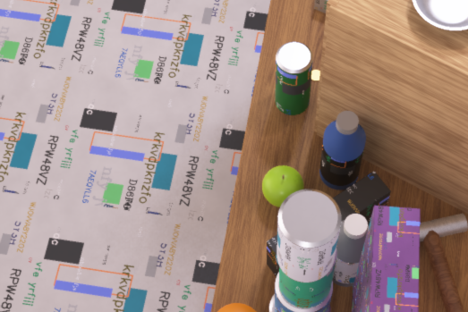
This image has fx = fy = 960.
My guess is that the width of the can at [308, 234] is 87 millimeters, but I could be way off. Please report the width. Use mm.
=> 64 millimeters
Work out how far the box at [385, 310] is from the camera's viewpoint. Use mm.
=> 1045 millimeters
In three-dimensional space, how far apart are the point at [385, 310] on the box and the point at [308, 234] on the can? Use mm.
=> 136 millimeters
